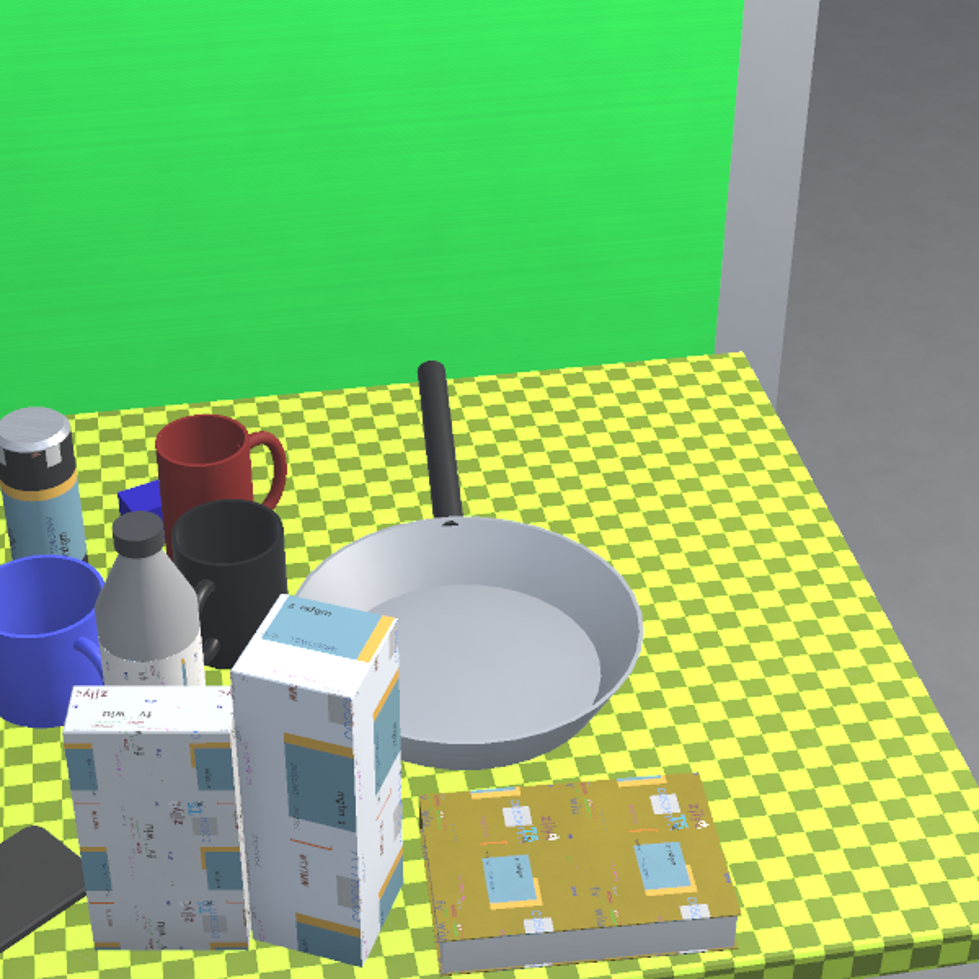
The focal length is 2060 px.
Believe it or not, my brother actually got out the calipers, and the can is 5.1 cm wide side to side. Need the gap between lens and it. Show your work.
True size = 5.1 cm (your figure)
Edges: (2, 492), (76, 482)
Size in pixels = sqrt((76 - 2)^2 + (492 - 482)^2) = 75 px
Distance = focal length * true size / size in pixels = 2060 * 5.1 / 75 = 140.1 cm
